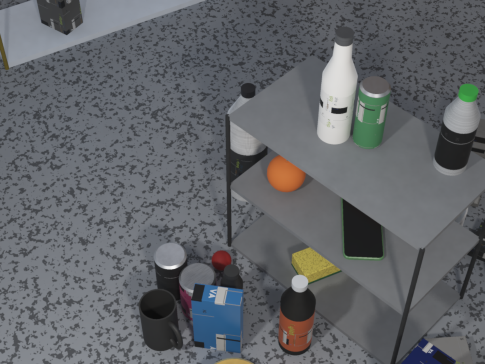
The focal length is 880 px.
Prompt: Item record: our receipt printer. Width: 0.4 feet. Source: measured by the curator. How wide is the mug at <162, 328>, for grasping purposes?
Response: 0.2 feet

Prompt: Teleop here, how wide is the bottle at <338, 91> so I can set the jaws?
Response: 0.2 feet

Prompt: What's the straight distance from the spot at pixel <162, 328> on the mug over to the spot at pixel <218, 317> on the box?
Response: 0.4 feet

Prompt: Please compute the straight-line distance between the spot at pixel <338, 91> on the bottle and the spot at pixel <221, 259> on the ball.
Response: 1.7 feet

